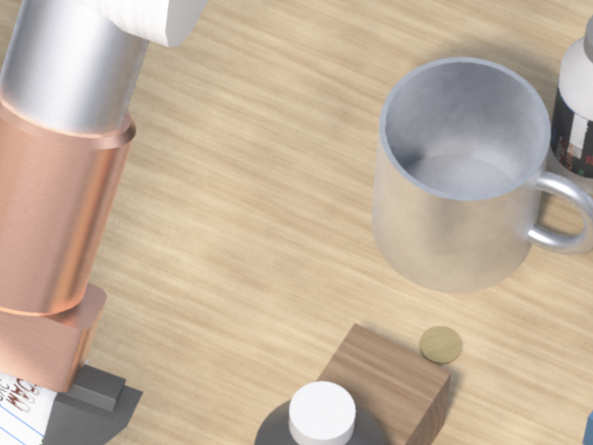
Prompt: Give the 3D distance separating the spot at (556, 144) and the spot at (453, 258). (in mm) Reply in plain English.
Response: ~94 millimetres

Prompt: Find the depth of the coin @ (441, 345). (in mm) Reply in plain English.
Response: 1661 millimetres from the camera.

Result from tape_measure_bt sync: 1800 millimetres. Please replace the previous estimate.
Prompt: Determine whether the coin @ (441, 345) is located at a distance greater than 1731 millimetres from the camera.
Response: Yes.

